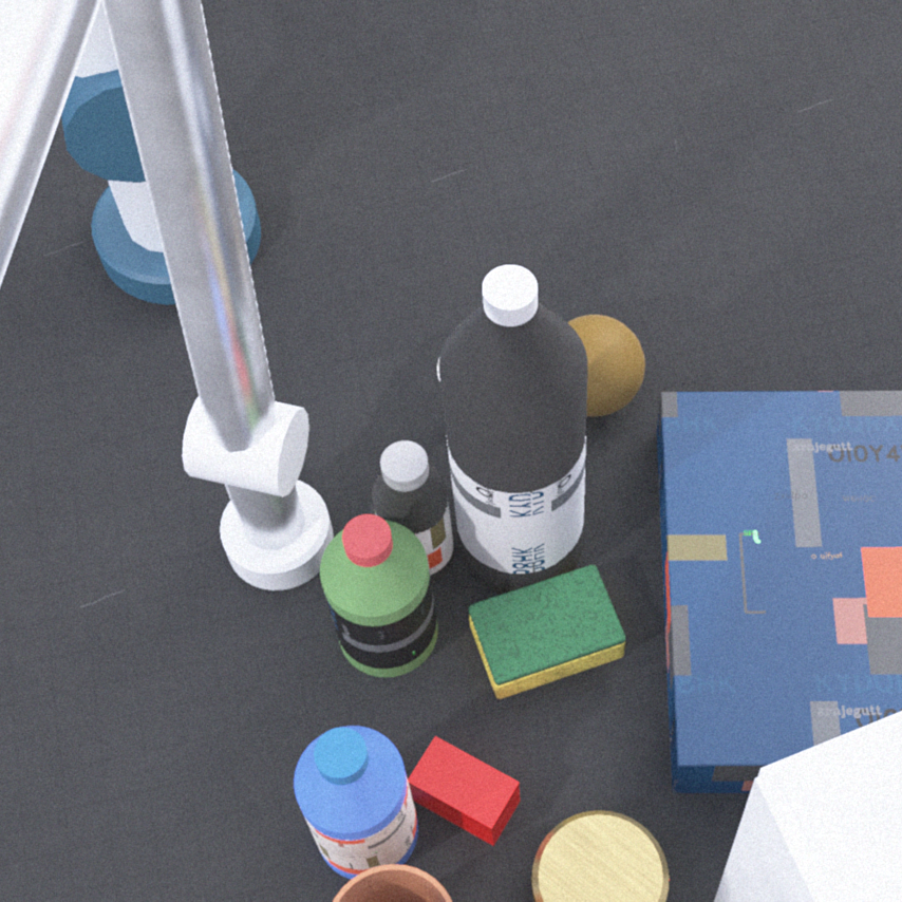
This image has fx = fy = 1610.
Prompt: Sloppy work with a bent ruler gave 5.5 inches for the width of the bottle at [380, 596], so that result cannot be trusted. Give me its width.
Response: 2.6 inches

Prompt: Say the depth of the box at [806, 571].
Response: 42.3 inches

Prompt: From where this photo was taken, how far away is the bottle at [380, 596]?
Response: 39.6 inches

